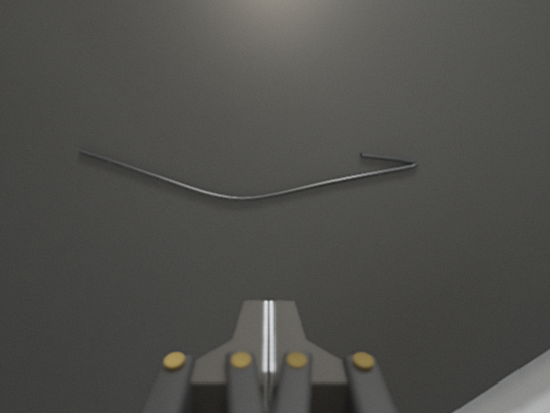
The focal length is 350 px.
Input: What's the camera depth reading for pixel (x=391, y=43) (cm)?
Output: 35.6
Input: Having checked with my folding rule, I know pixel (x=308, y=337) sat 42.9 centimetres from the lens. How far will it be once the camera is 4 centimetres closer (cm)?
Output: 38.9
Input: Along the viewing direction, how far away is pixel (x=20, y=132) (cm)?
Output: 35.8
